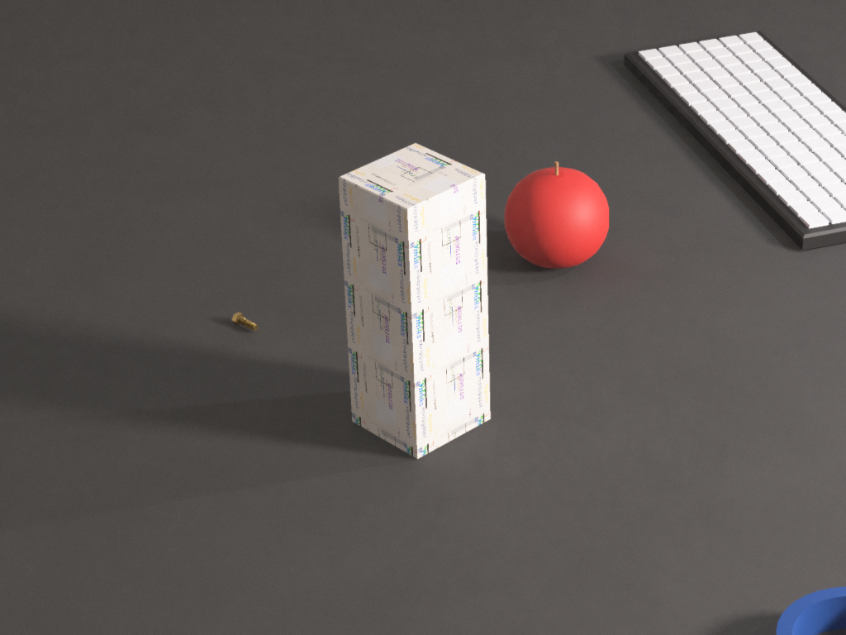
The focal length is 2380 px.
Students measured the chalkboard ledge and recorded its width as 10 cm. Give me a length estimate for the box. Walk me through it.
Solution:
Depth ~ 155.0 cm
Edge pixels: (409, 146), (426, 453)
Apparent size = sqrt((426 - 409)**2 + (453 - 146)**2) = 307 px
Real size = depth * apparent size / focal length = 155.0 * 307 / 2380 = 20.0 cm
